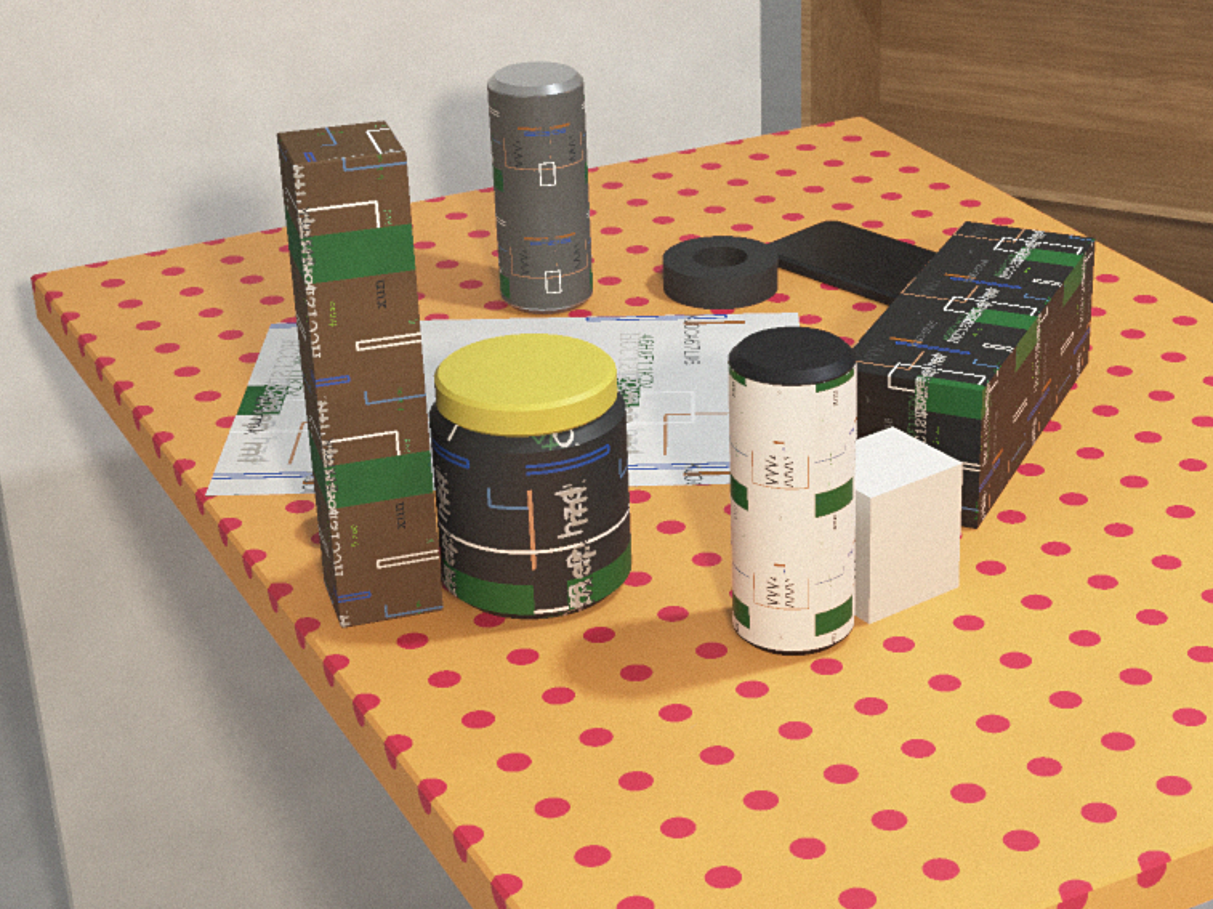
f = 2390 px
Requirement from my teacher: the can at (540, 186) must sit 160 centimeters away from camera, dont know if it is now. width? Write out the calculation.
Depth ≈ 132.7 cm
Edges: (493, 189), (586, 185)
Apparent size = √((586 - 493)² + (189 - 185)²) = 93 px
True size = depth · apparent size / focal length = 132.7 · 93 / 2390 = 5.2 cm
